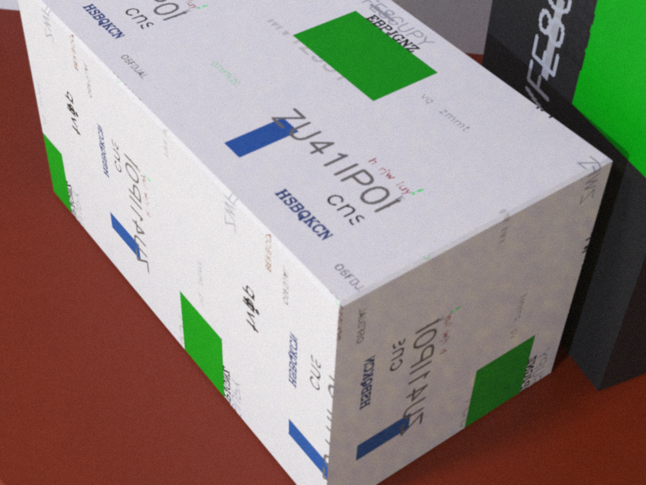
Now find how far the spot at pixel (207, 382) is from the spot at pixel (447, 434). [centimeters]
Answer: 6.3
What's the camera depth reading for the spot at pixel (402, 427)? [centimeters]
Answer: 25
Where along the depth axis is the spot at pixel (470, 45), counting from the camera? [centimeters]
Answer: 38.8
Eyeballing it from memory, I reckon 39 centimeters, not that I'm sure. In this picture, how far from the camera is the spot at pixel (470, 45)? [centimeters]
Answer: 38.8
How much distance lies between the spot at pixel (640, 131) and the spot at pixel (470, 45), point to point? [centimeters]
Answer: 15.9
